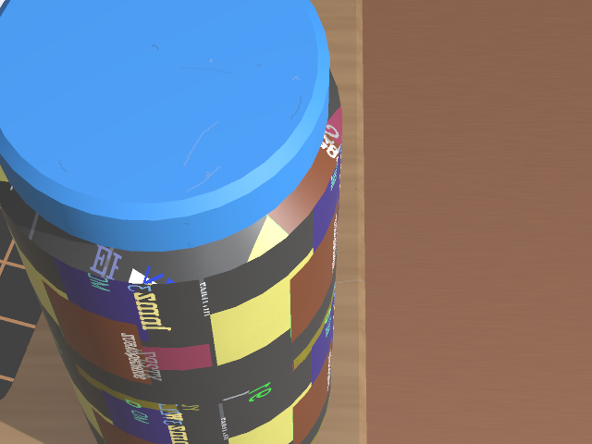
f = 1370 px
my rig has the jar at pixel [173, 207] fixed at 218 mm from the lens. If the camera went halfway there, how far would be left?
109 mm
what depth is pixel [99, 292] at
240 mm
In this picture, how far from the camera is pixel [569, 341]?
1190 mm
